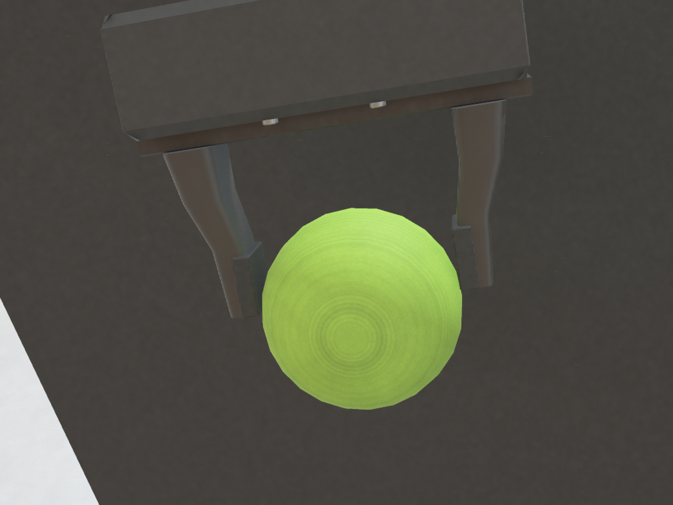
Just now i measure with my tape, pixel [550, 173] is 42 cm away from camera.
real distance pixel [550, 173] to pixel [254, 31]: 18.5 cm
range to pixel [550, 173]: 42 cm
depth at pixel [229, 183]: 32 cm
